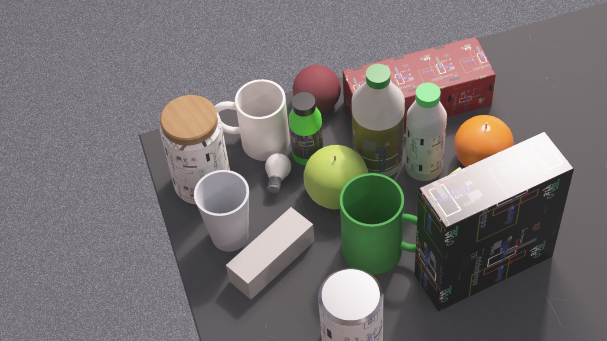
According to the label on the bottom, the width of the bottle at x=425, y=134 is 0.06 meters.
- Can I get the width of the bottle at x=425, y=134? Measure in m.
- 0.06 meters
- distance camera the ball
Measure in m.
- 1.88 meters
